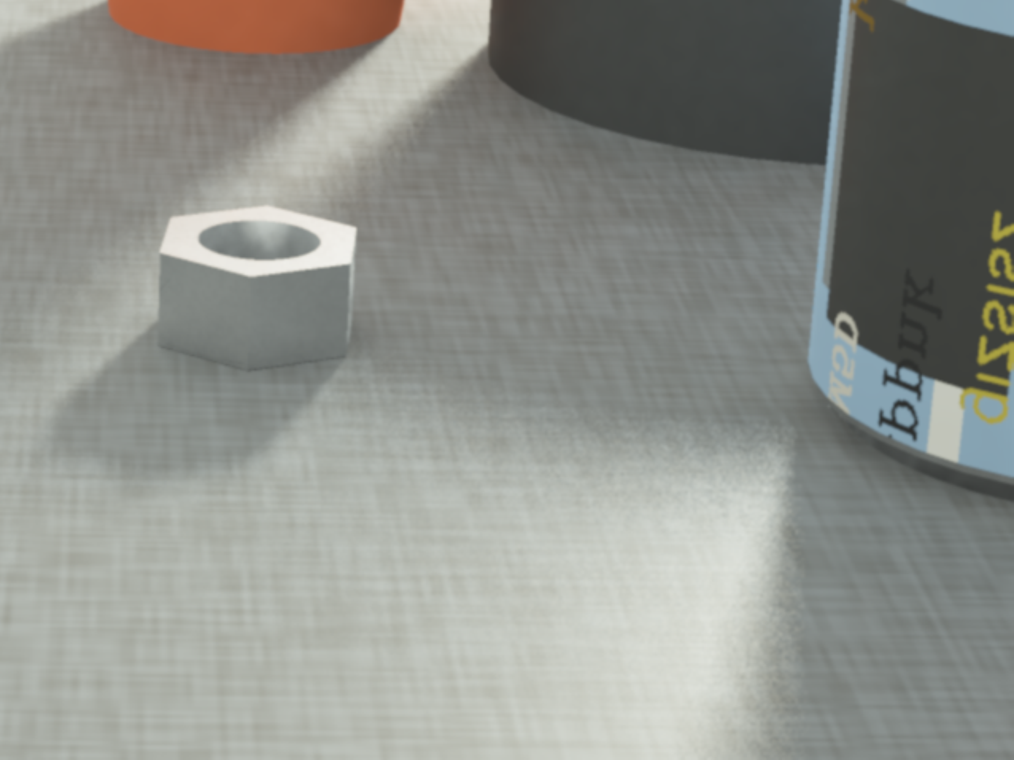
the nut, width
Approx. 2.6cm.
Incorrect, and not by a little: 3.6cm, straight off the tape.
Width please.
3.6cm.
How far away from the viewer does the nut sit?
Approx. 60.5cm.
